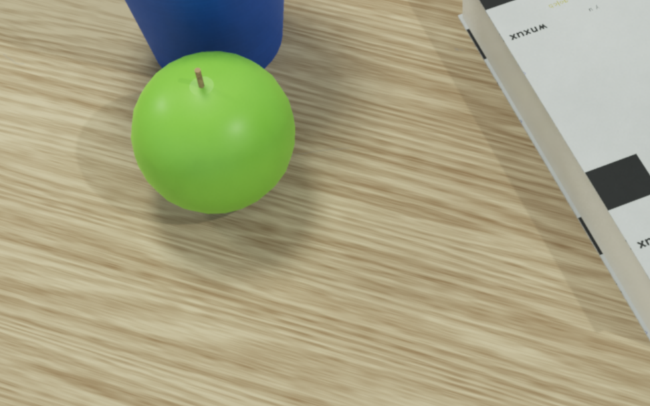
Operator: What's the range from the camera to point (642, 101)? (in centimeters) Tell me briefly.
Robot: I'd estimate 53.8 centimeters.
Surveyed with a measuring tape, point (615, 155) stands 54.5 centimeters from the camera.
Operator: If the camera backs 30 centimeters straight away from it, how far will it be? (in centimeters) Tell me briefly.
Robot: That comes to 84.5 centimeters.
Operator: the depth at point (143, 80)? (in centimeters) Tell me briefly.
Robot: The camera is 63.5 centimeters from point (143, 80).
